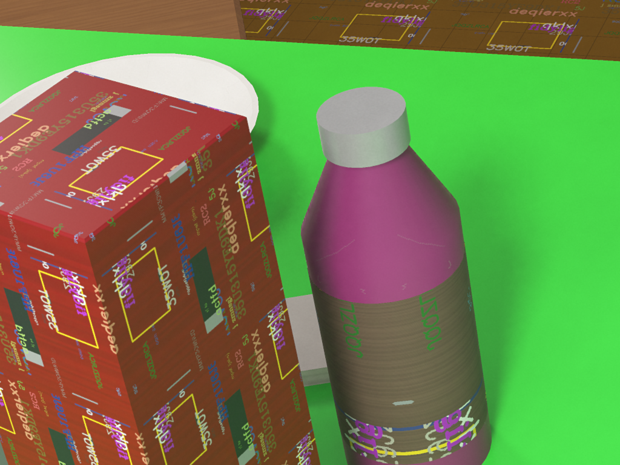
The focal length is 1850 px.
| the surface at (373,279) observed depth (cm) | 61.9 |
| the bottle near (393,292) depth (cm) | 62.2 |
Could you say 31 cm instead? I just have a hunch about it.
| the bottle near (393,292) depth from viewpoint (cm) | 62.2 |
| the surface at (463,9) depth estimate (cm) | 283.6 |
